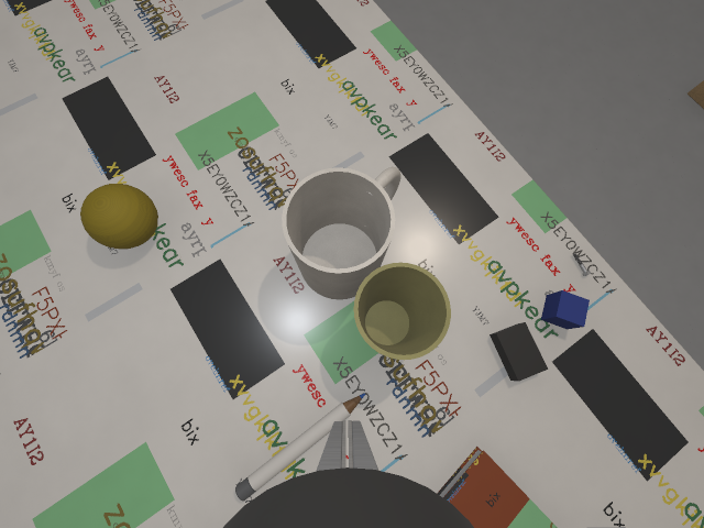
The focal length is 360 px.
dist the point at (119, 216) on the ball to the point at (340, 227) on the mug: 7.3 in.
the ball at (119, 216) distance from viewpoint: 11.3 in.
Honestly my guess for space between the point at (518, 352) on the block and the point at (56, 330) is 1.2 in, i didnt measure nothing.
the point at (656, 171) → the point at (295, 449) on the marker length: 55.5 in.
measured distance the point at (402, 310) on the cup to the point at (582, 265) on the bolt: 7 in.
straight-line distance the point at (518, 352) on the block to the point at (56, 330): 15.8 in.
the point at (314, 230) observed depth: 13 in.
